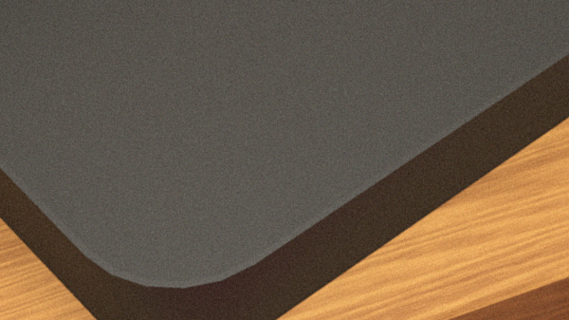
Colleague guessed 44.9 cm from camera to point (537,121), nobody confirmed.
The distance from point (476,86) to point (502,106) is 4.1 cm.
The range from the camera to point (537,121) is 58.1 cm.
